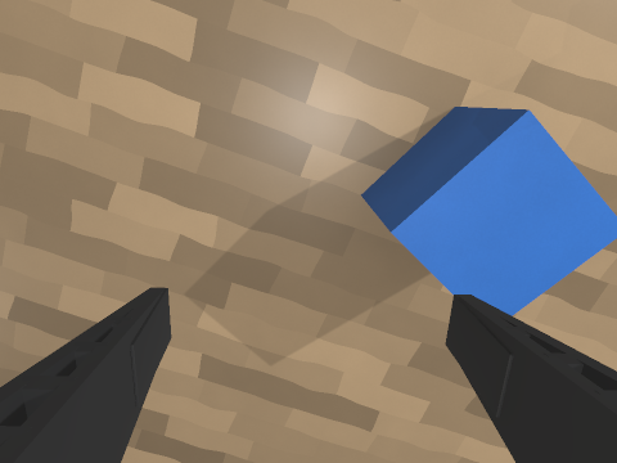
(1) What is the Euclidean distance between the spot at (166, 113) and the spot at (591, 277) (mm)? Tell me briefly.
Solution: The distance is about 232 millimeters.
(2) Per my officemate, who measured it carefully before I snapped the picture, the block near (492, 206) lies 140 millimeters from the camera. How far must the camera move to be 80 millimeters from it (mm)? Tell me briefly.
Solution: That would be 60 millimeters.
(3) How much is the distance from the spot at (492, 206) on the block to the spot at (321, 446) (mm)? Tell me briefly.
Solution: Straight line: 179 millimeters.
